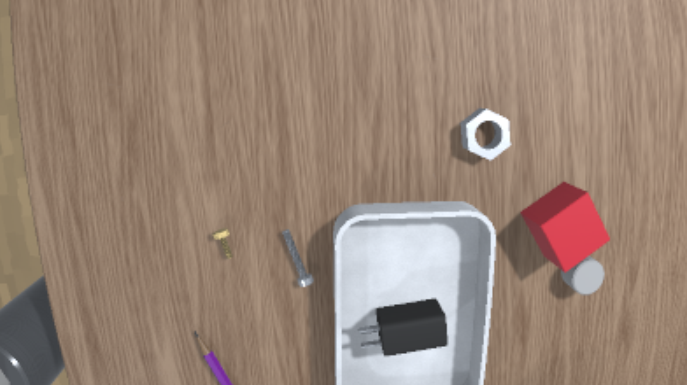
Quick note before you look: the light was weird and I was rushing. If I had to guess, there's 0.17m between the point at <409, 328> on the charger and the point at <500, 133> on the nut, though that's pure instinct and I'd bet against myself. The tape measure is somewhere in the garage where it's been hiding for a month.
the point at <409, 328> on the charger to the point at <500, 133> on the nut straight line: 0.15m
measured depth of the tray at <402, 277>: 0.42m
